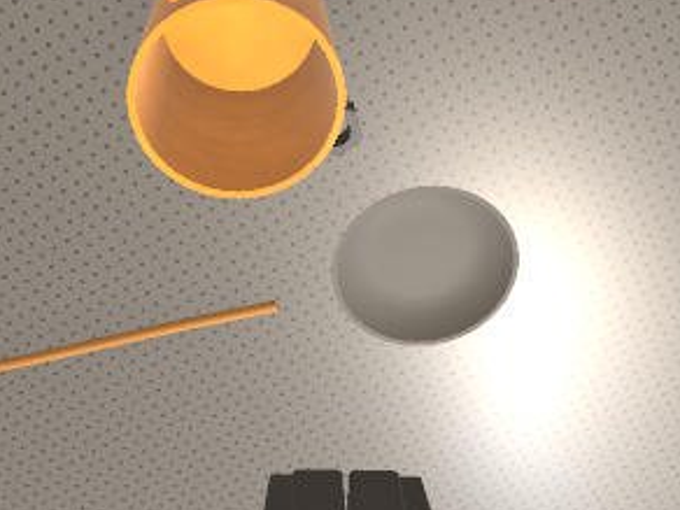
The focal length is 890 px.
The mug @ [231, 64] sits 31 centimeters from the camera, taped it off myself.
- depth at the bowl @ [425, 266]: 36.2 centimeters
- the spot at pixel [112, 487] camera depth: 41.3 centimeters
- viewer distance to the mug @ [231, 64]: 31 centimeters
